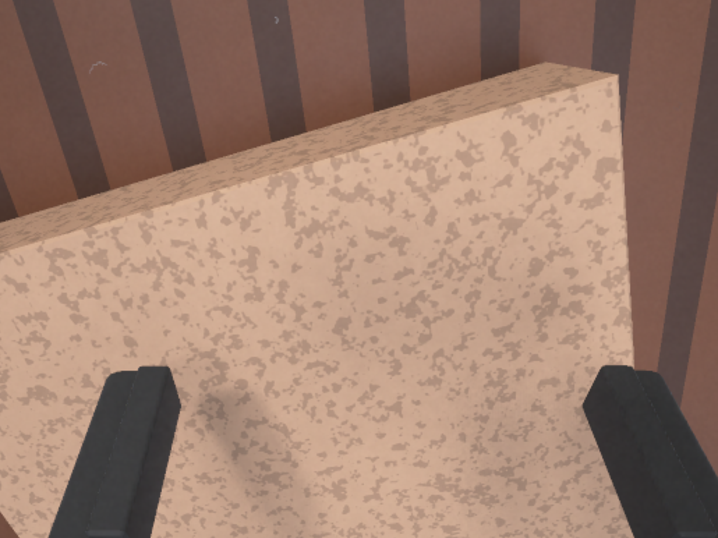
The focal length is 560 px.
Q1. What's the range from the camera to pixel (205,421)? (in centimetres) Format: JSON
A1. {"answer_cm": 13.6}

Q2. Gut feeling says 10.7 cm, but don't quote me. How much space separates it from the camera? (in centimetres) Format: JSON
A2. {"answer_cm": 13.6}

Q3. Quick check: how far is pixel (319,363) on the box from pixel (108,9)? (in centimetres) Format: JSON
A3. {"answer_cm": 9.9}

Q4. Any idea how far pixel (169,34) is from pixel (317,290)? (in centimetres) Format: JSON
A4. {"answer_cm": 7.4}

